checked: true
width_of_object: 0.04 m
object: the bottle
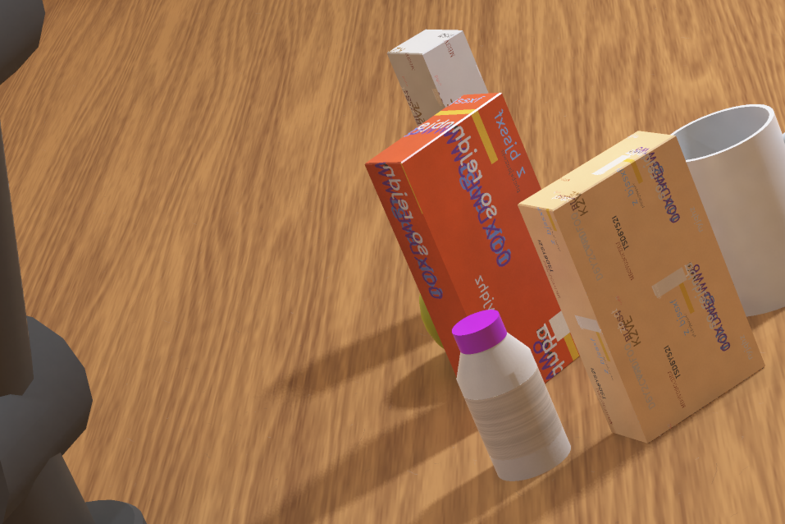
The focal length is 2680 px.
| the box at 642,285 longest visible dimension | 0.14 m |
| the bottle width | 0.04 m |
